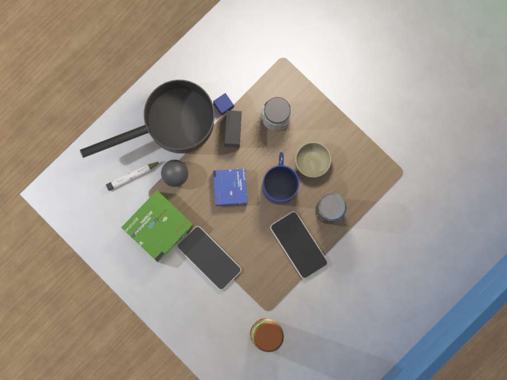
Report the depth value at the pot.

3.1 m

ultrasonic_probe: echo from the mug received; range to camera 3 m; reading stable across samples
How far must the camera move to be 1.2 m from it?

1.8 m

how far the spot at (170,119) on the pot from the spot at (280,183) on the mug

0.3 m

